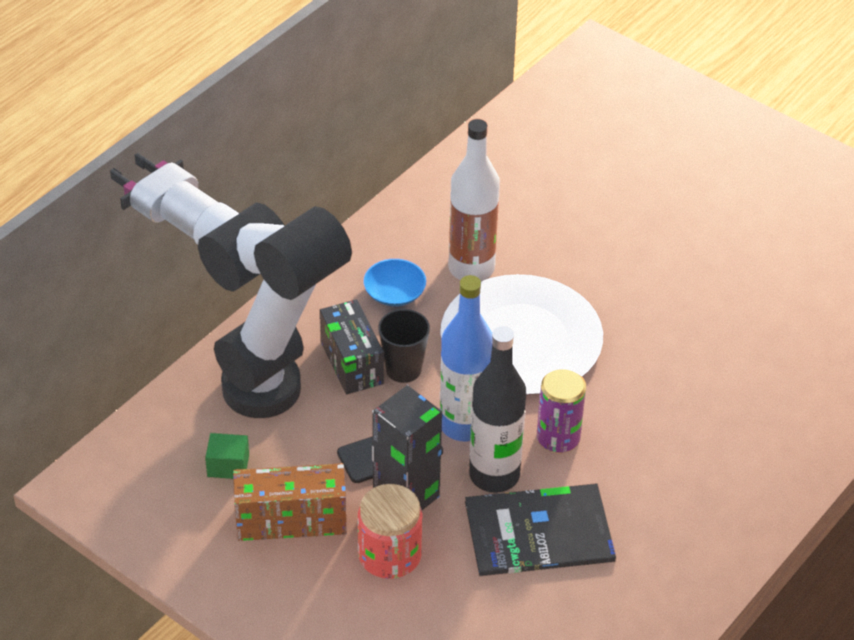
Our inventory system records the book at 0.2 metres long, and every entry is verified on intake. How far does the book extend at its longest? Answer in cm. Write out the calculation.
Real size ≈ 20.0 cm (your figure)
There's nothing to calculate: the length is 20.0 cm.
